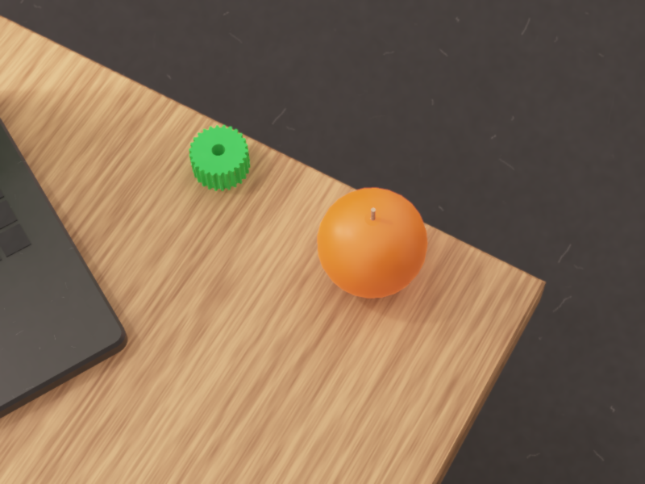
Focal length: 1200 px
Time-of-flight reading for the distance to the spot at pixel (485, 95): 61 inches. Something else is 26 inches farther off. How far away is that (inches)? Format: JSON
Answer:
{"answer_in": 87}
